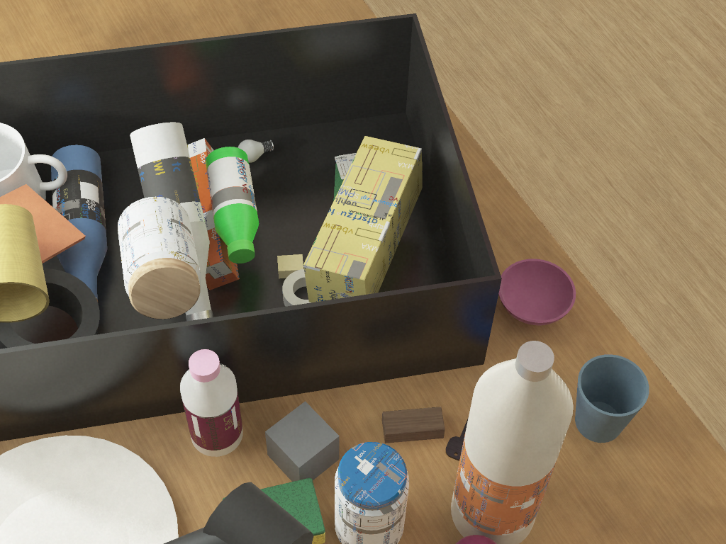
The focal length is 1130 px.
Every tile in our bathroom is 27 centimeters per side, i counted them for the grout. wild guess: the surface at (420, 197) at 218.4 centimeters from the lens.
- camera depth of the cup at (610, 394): 124 centimeters
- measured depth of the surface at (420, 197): 141.9 centimeters
